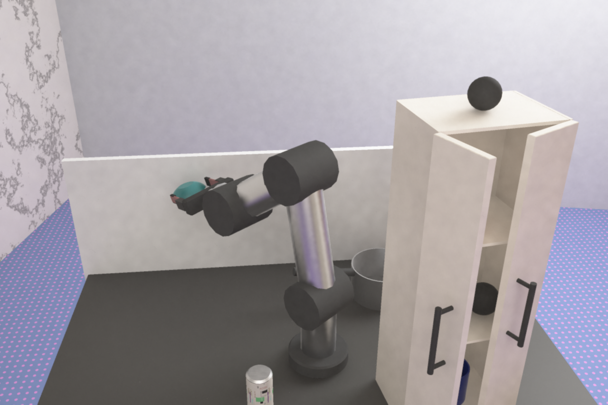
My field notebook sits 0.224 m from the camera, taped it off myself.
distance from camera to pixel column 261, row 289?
Roughly 1.66 m
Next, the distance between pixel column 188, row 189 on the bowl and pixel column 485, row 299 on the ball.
Roughly 0.79 m
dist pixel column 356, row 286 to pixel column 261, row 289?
Roughly 0.269 m
